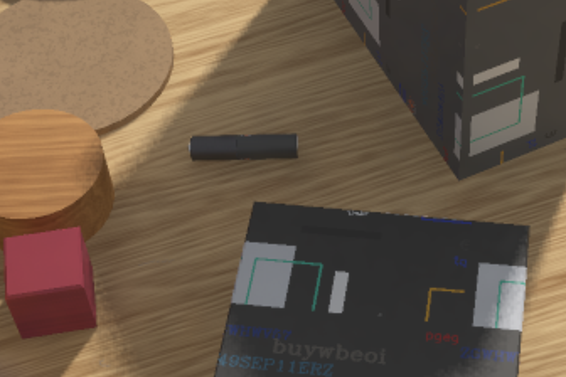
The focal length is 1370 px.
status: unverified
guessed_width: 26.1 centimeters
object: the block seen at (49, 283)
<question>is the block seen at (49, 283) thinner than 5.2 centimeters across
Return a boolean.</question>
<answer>true</answer>
